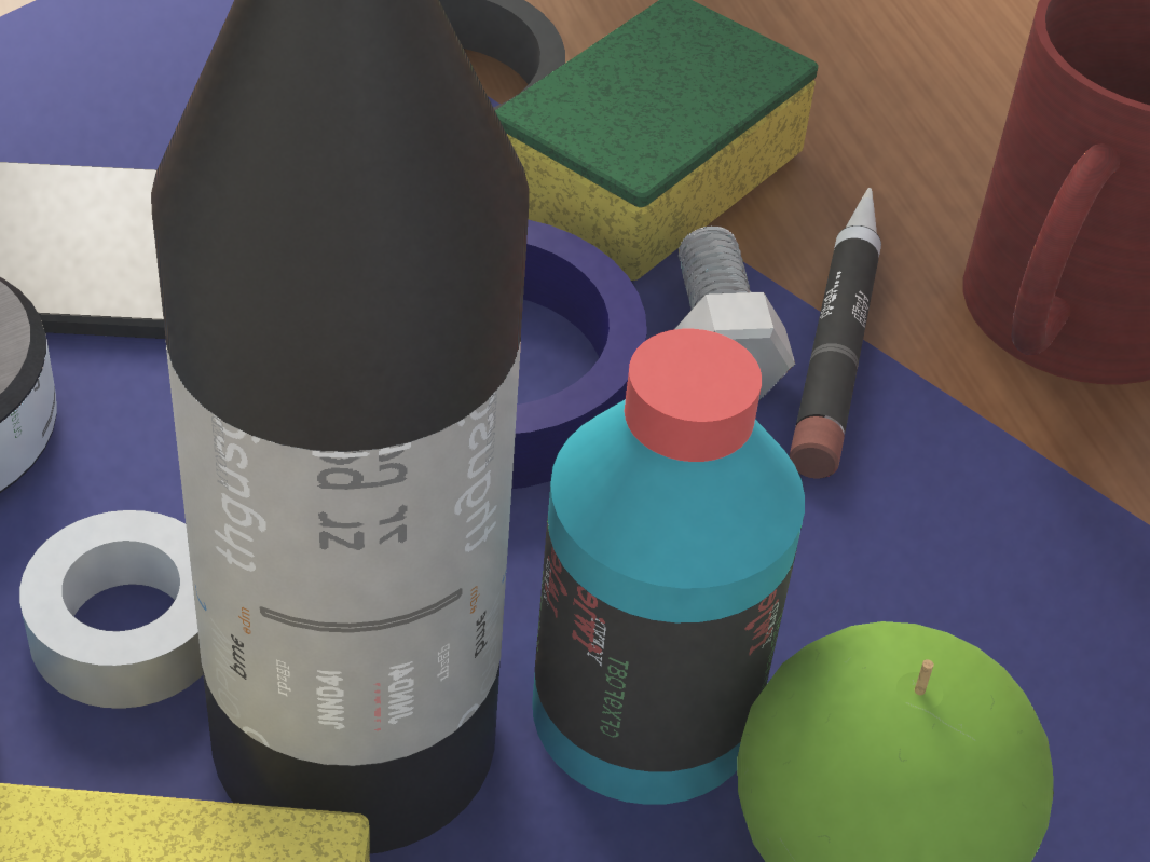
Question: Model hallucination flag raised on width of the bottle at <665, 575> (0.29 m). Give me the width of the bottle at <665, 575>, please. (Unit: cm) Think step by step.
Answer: Depth ≈ 48.1 cm
Edge pixels: (546, 540), (787, 591)
Size in the image = √((787 - 546)² + (591 - 540)²) = 246 px
Focal length ≈ 2010 px
True size = depth × size in the image / focal length = 48.1 × 246 / 2010 = 5.9 cm
